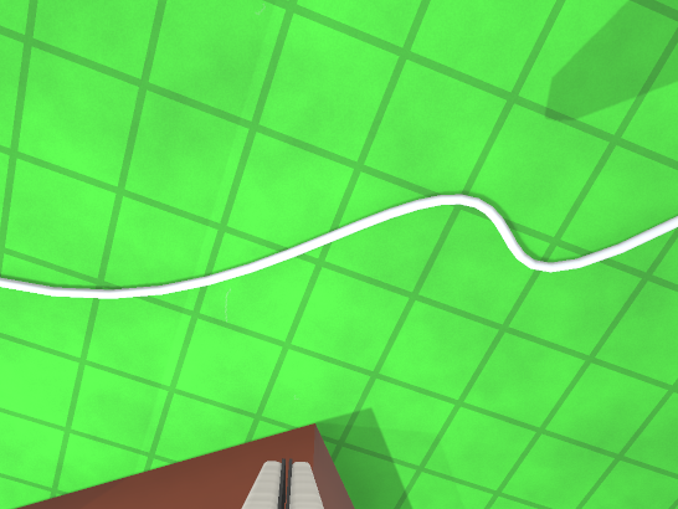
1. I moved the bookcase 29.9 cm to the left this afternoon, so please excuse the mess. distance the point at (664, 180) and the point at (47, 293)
30.7 cm or so.
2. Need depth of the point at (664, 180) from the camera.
Looks like 22.6 cm.
